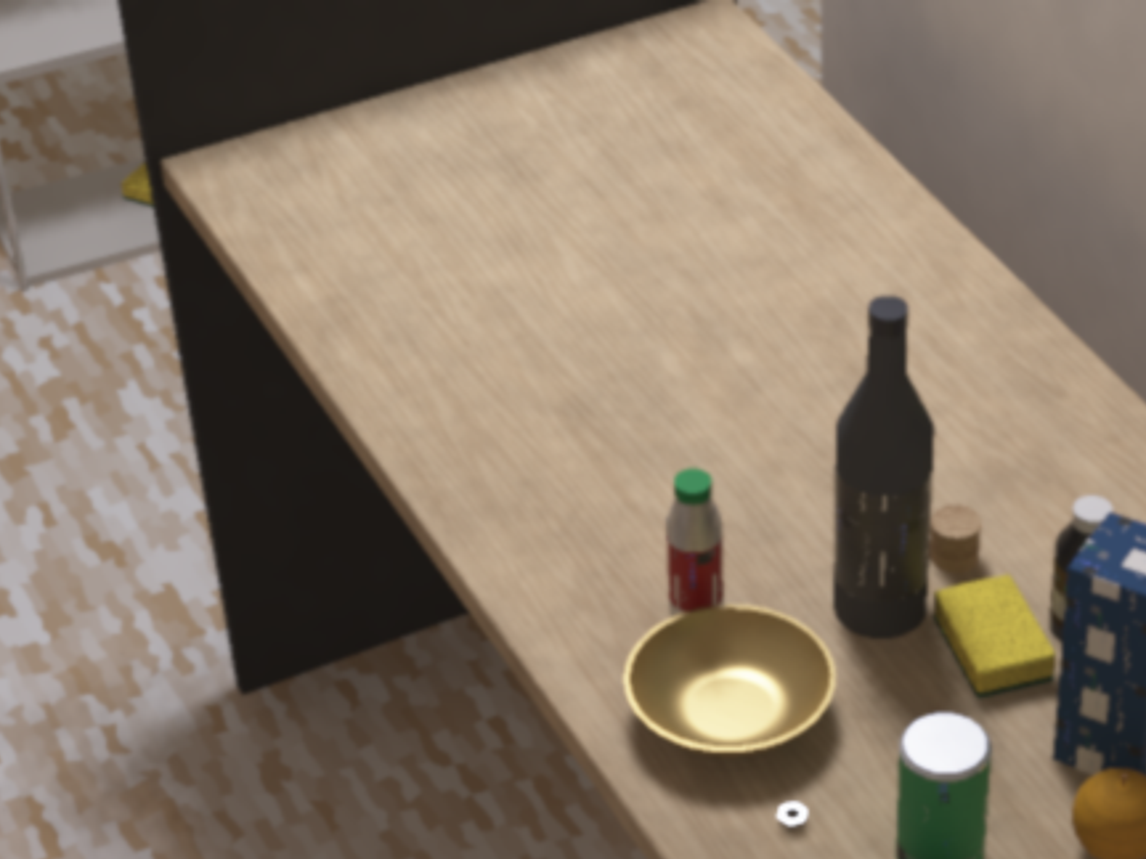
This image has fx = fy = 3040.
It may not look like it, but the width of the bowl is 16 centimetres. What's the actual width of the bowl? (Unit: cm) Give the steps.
Real size ≈ 16.0 cm (from the question)
Answer: 16.0 cm
